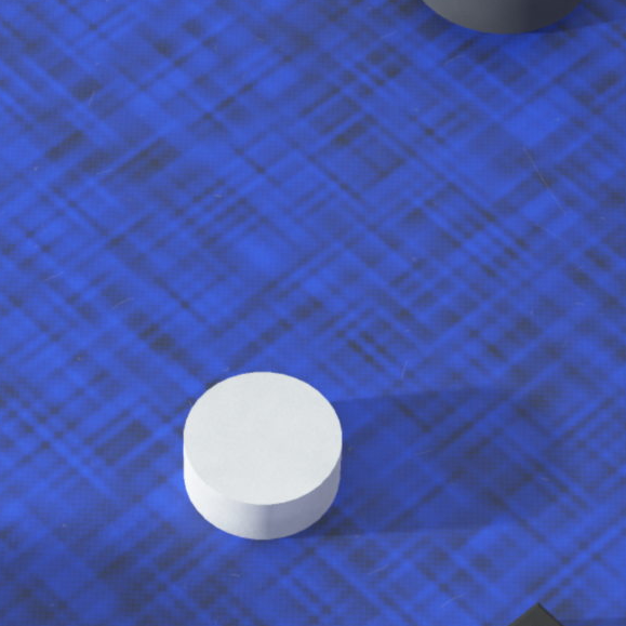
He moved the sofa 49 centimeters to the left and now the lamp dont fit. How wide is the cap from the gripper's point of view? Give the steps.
Depth ≈ 107.0 cm
Edge pixels: (184, 455), (341, 455)
Span in pixels = 341 − 184 = 157 px
Focal length ≈ 3240 px
Physical span = depth × span in pixels ÷ focal length = 107.0 × 157 ÷ 3240 = 5.2 cm
